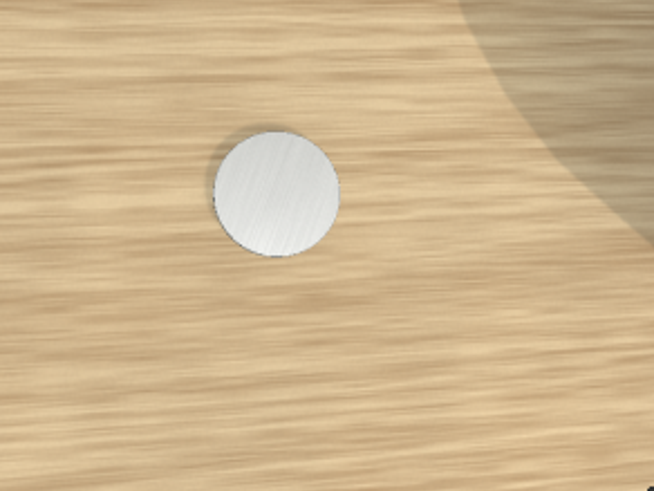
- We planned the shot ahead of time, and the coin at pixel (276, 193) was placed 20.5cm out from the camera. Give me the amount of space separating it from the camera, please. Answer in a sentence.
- Seen from the camera, the coin at pixel (276, 193) lies at a depth of 20.5cm.
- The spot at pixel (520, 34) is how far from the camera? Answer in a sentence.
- Along the camera's viewing axis, the spot at pixel (520, 34) is 21.6cm out.
